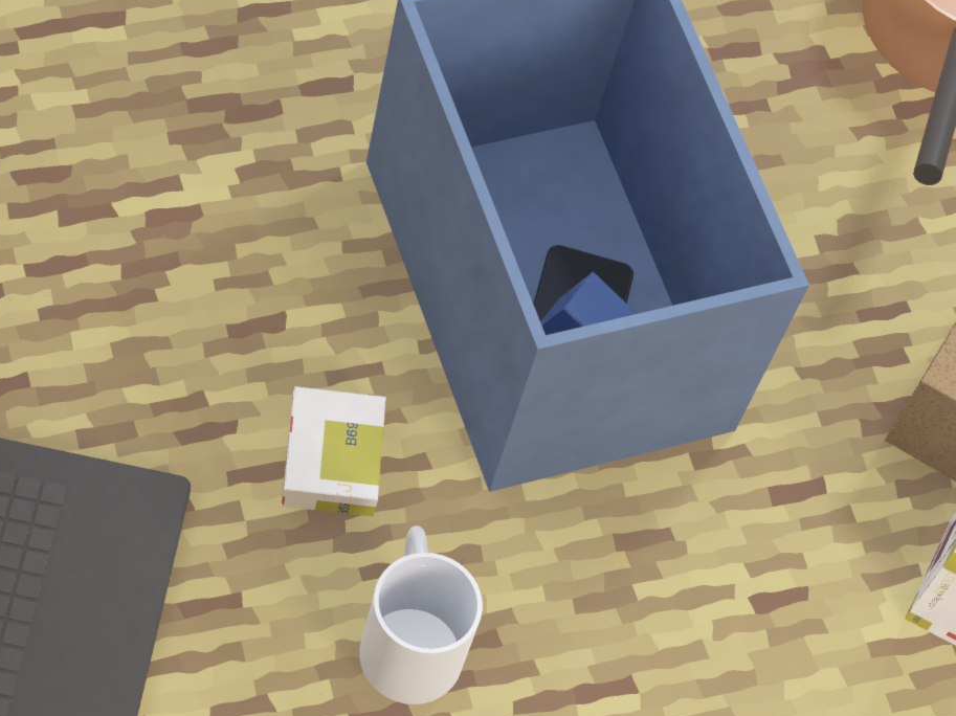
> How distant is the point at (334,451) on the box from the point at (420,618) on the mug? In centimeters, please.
14
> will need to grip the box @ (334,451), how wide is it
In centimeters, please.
7
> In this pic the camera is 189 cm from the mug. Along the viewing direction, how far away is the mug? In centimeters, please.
189
